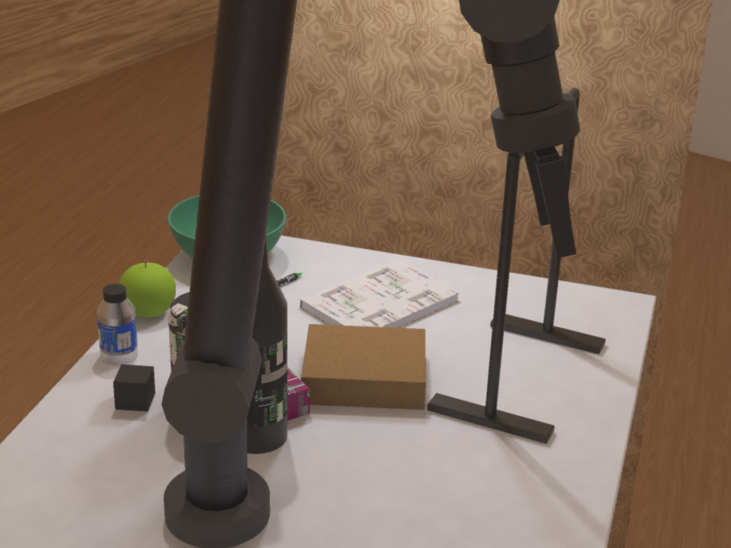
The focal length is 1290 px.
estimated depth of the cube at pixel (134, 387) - 161 cm
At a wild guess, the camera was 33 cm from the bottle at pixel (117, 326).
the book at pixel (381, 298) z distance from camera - 186 cm
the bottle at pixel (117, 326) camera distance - 169 cm
